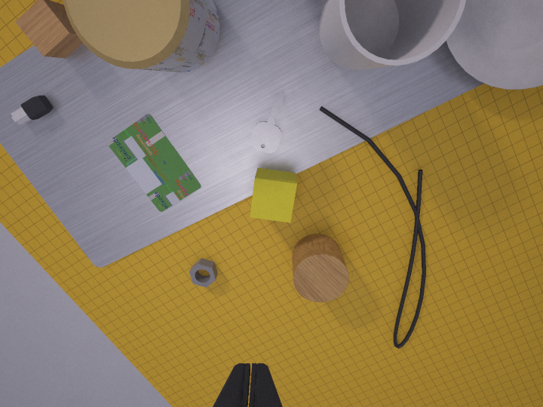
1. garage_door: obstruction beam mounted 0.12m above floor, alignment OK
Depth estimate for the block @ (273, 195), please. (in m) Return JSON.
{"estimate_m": 0.308}
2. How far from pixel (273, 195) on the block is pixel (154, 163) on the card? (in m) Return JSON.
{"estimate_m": 0.126}
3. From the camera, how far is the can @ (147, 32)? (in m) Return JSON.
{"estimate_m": 0.2}
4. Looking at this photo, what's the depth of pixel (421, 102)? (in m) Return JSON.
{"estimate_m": 0.313}
